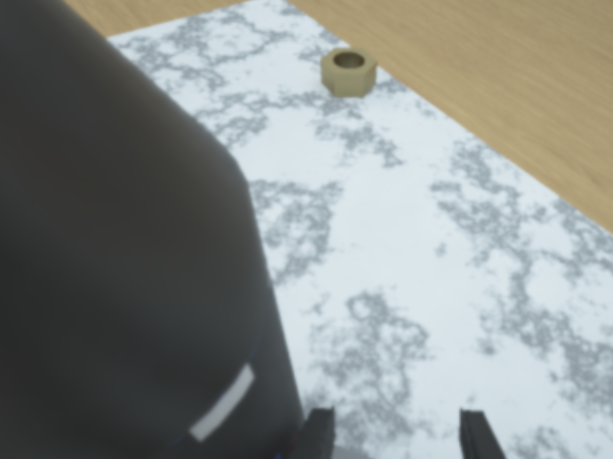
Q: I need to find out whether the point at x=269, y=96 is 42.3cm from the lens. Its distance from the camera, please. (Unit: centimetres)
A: 35.7cm.
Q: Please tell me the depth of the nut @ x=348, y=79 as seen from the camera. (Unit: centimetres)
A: Its depth is about 34cm.
